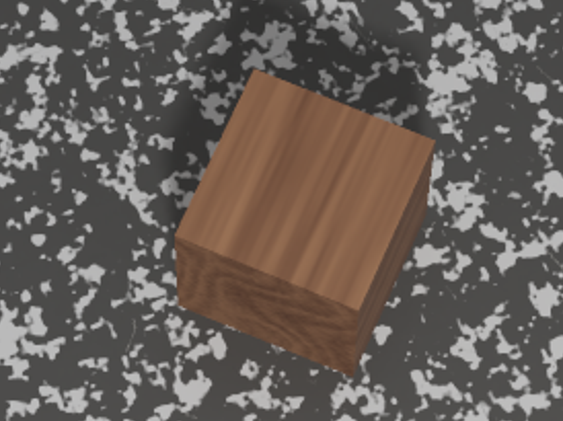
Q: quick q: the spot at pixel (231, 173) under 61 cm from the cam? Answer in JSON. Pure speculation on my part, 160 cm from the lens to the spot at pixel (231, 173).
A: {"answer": false}
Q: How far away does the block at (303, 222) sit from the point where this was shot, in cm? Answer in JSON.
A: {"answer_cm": 81}
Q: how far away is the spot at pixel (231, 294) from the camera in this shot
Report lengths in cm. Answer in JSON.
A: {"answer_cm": 83}
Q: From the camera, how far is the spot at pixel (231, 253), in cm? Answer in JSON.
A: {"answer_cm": 81}
